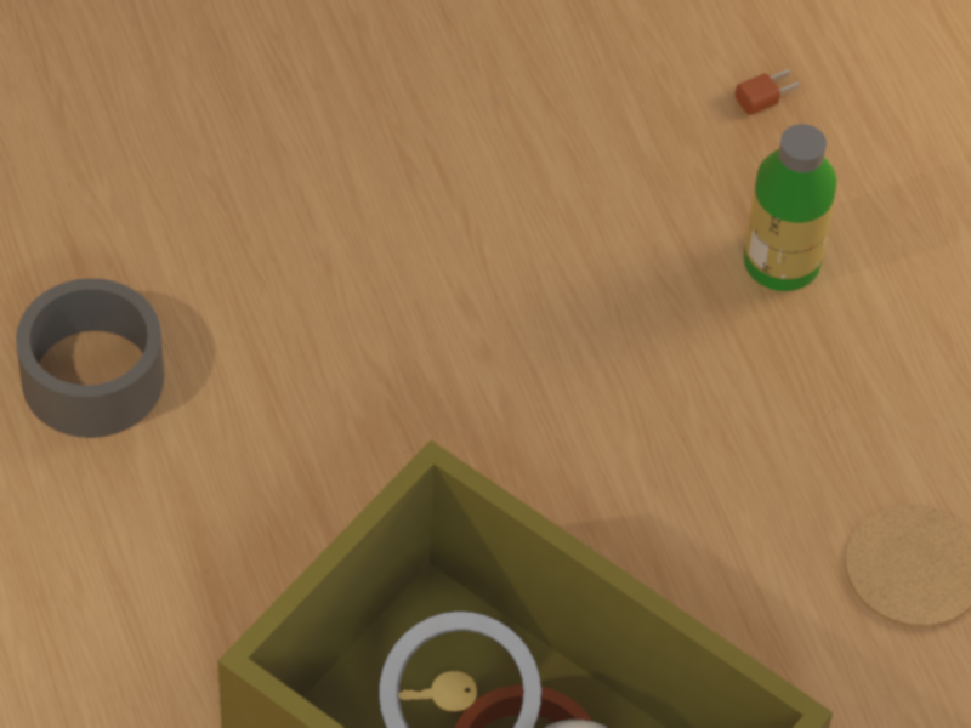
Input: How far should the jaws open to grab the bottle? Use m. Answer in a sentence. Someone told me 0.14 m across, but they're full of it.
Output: For the bottle, the width is 0.05 m.
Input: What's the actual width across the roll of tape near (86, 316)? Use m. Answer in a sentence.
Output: The width across the roll of tape near (86, 316) works out to 0.09 m.
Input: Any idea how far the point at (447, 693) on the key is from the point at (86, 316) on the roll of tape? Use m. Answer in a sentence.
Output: From the point at (447, 693) on the key to the point at (86, 316) on the roll of tape it is 0.36 m.
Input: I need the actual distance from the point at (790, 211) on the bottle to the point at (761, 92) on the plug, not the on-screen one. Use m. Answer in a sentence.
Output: Measured point to point, the point at (790, 211) on the bottle and the point at (761, 92) on the plug are 0.17 m apart.
